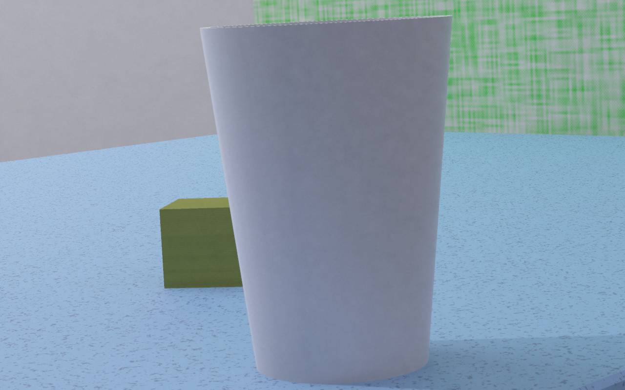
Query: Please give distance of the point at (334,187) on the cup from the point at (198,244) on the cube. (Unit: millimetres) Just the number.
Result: 182
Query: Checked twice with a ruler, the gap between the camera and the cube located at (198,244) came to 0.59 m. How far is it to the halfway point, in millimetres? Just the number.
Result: 295
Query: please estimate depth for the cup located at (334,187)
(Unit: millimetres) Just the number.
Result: 418
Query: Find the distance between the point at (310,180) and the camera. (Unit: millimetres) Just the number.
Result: 418
